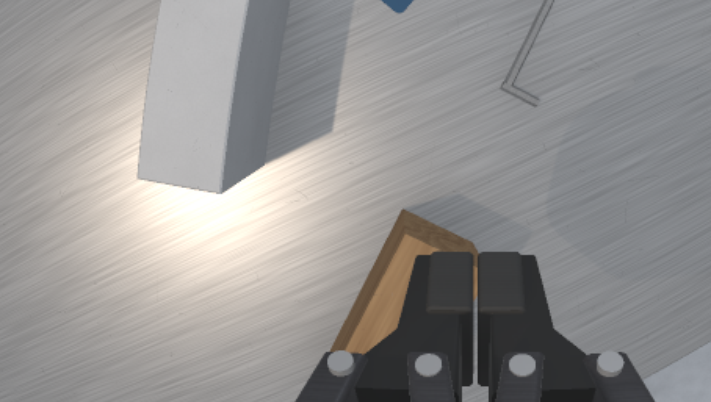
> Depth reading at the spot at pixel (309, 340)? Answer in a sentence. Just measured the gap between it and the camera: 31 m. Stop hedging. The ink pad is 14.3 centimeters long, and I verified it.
It looks closer to 31 centimeters, so I'd double-check that 31 m.
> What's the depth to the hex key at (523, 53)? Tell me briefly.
Around 27 centimeters.
